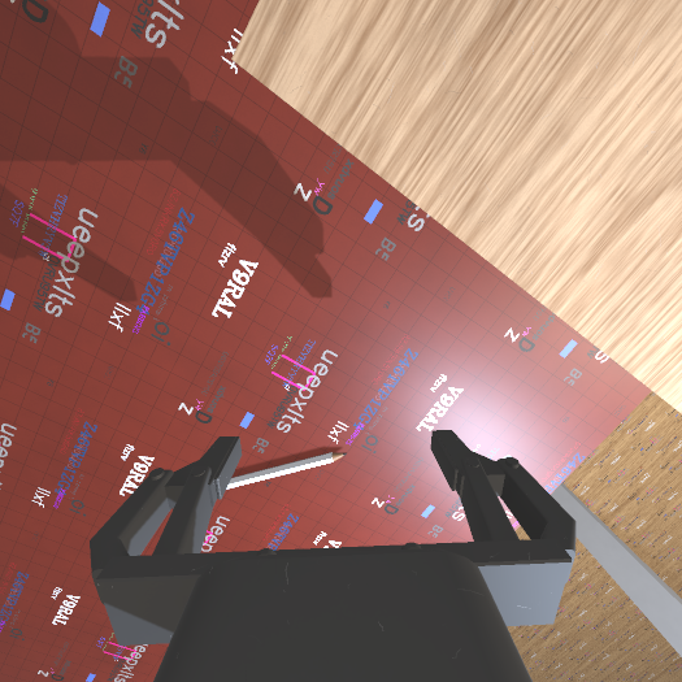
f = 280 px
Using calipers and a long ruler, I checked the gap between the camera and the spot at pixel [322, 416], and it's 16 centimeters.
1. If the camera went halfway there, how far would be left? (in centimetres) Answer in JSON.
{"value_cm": 8}
